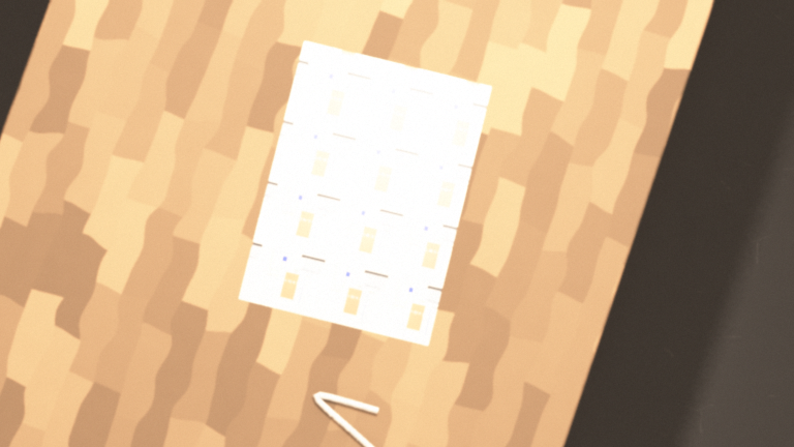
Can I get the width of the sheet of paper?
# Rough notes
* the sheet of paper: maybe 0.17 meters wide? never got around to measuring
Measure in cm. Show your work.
Depth ≈ 470.7 cm
Edge pixels: (271, 169), (459, 216)
Apparent size = sqrt((459 - 271)^2 + (216 - 169)^2) = 194 px
Focal length ≈ 4340 px
True size = depth * apparent size / focal length = 470.7 * 194 / 4340 = 21.0 cm
